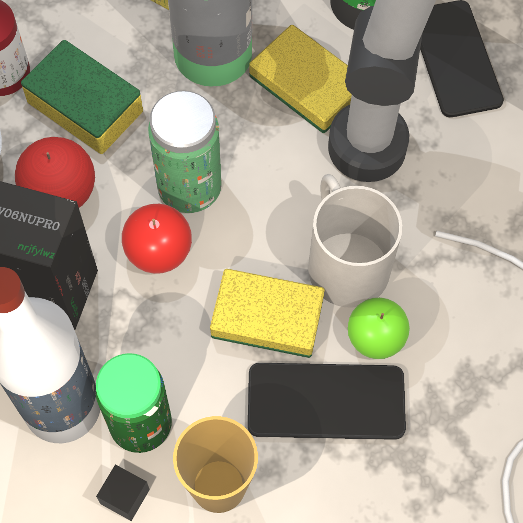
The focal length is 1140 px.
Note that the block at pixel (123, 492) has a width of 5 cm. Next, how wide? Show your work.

Real size = 5.0 cm (from the question)
So the width is 5.0 cm.
